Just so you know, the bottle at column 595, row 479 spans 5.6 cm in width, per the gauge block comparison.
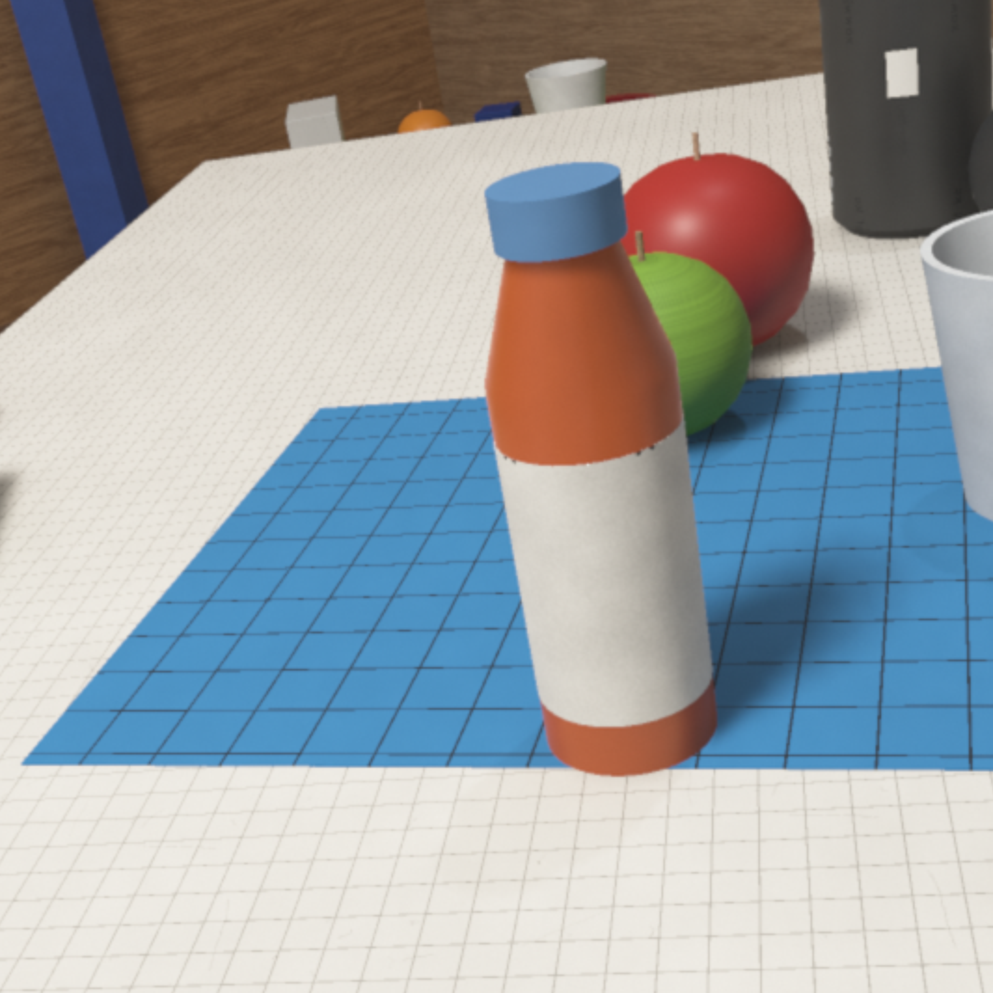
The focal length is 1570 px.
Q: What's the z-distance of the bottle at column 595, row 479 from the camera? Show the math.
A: True size ≈ 5.6 cm (from the question)
Opposite edges: (501, 486), (686, 454)
Size in the image = √((686 - 501)² + (486 - 454)²) = 188 px
Depth = focal length · true size / size in the image = 1570 · 5.6 / 188 = 46.8 cm
